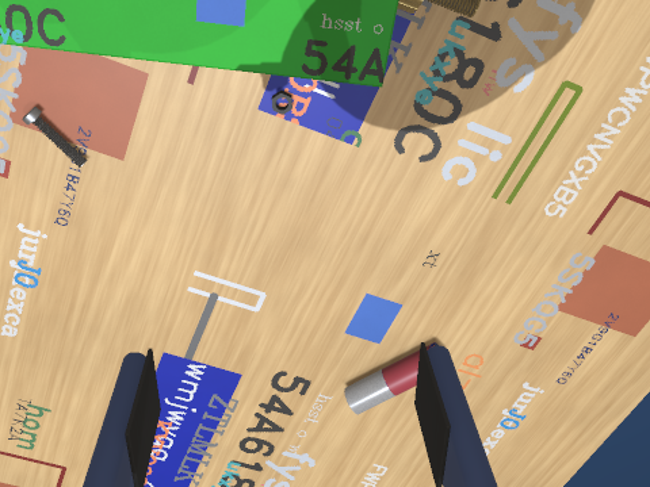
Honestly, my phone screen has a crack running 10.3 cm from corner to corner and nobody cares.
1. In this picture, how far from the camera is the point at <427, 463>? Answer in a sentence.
The point at <427, 463> sits 46.7 cm from the camera.
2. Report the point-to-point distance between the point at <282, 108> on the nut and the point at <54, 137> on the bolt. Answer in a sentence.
The direct distance between the point at <282, 108> on the nut and the point at <54, 137> on the bolt works out to 11.3 cm.
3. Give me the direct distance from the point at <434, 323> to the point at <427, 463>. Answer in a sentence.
The distance from the point at <434, 323> to the point at <427, 463> is 12.4 cm.
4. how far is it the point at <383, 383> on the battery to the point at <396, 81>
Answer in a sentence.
The direct distance between the point at <383, 383> on the battery and the point at <396, 81> works out to 18.3 cm.
